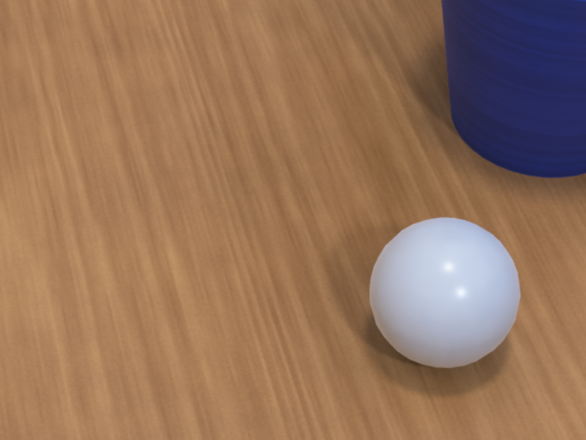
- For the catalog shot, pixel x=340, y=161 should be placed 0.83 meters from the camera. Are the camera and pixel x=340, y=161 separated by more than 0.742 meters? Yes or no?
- no
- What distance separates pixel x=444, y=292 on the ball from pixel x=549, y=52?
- Roughly 0.078 meters.
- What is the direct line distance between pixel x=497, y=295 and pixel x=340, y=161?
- Around 0.094 meters, point to point.
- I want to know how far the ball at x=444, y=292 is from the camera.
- Roughly 0.362 meters.
